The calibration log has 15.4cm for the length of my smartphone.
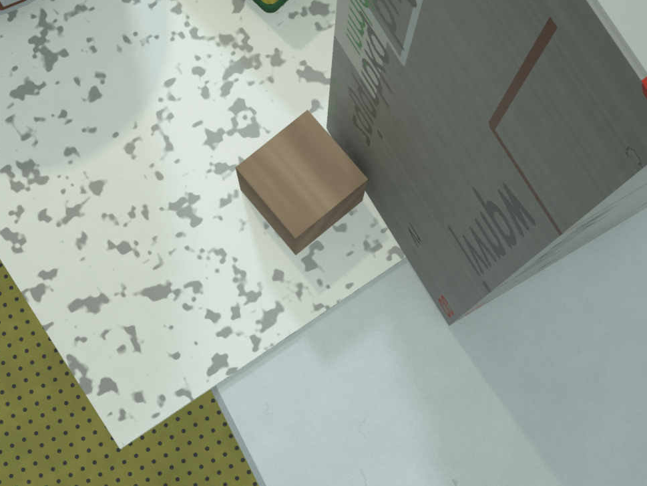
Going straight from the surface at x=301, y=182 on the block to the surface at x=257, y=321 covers 4.7cm.
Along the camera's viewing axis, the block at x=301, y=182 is 29.8cm out.
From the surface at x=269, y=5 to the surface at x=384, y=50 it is 11.8cm.
